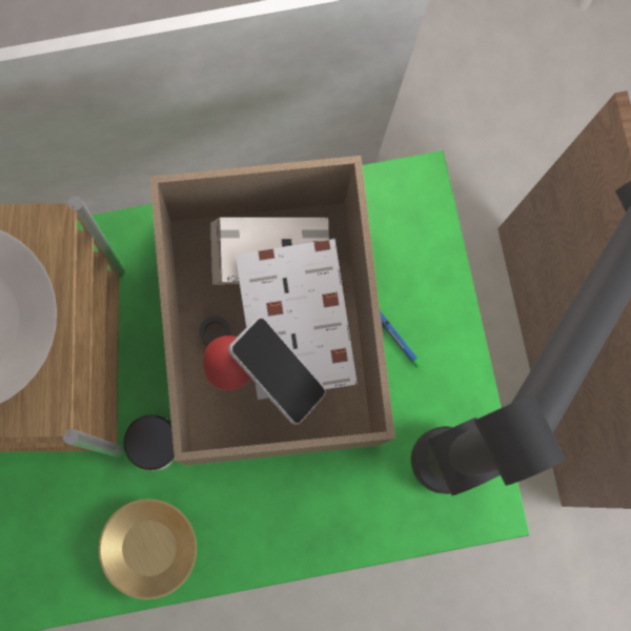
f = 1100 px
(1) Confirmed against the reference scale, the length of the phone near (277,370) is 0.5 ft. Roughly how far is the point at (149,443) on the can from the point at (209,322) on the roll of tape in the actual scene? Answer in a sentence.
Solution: I get 0.7 ft.
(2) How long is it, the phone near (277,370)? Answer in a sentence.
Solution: No need to estimate: it's 0.5 ft.
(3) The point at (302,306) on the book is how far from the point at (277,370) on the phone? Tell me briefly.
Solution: 0.4 ft
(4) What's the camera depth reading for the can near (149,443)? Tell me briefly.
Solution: 5.7 ft from the camera.
